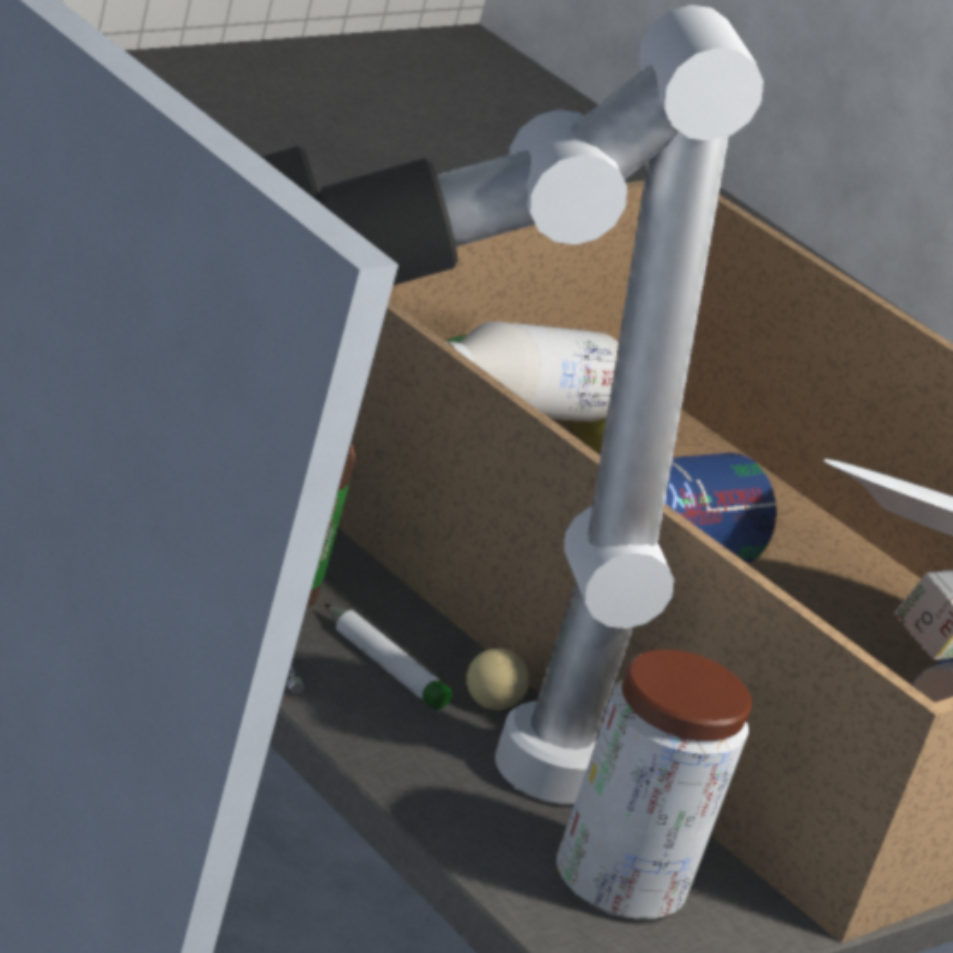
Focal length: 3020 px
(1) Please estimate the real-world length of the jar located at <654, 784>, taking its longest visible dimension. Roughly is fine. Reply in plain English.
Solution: 16 centimeters, roughly.
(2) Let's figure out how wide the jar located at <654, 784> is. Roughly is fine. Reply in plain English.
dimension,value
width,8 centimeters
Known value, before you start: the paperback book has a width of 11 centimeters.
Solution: Based on your figure, 8 centimeters.
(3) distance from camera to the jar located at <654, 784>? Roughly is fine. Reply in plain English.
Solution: It's 176 centimeters away.
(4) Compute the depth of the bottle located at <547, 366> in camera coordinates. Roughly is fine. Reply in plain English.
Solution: 211 centimeters from the camera.
